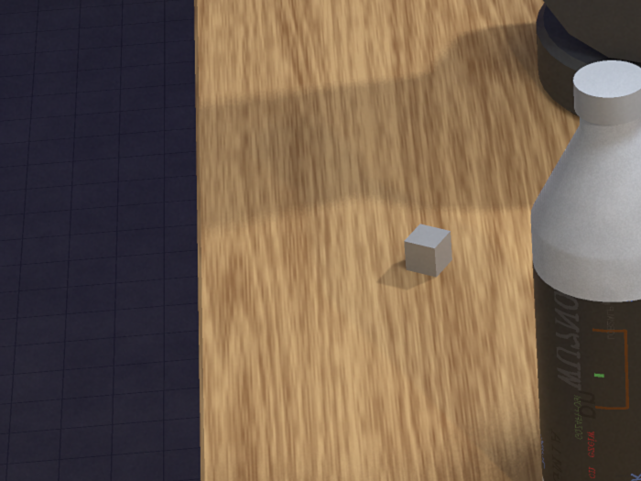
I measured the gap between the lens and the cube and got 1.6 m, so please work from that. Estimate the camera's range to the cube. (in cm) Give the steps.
Depth = 160.0 cm (your figure)
Answer: 160.0 cm
